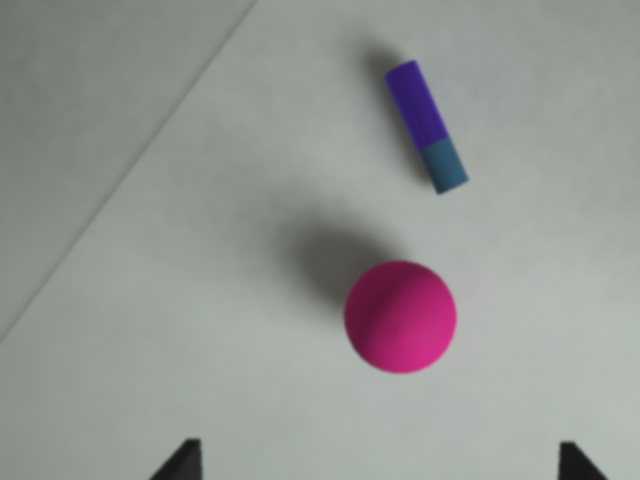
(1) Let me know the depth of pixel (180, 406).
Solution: 0.289 meters
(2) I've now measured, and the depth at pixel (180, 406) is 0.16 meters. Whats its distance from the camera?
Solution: 0.16 meters
